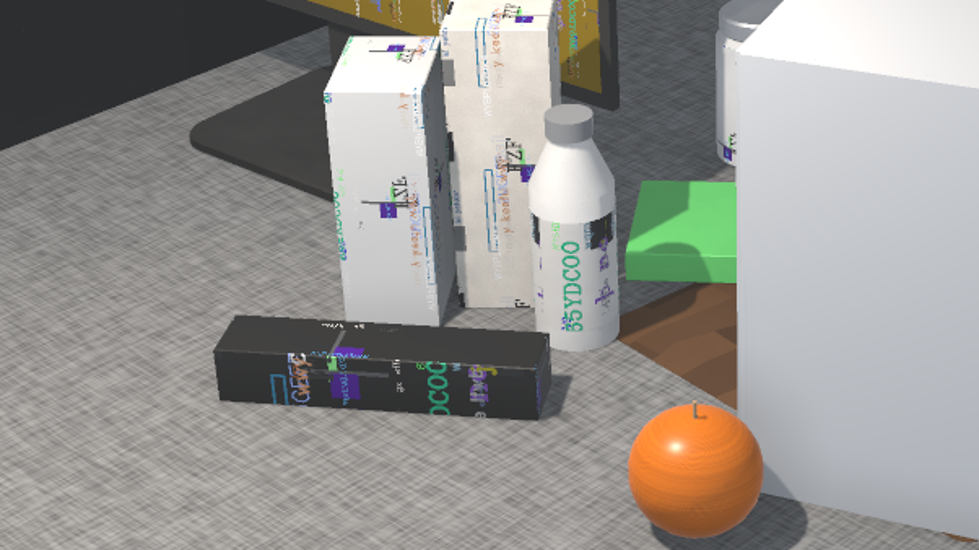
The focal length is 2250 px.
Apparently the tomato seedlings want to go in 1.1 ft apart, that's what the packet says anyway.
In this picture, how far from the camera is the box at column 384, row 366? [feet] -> 4.4 ft
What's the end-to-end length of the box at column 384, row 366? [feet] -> 0.7 ft
